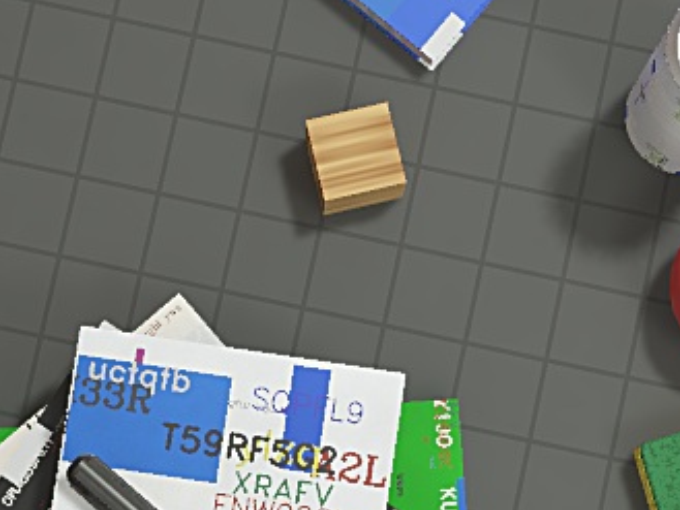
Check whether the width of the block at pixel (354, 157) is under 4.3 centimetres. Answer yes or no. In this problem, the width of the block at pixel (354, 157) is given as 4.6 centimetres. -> No
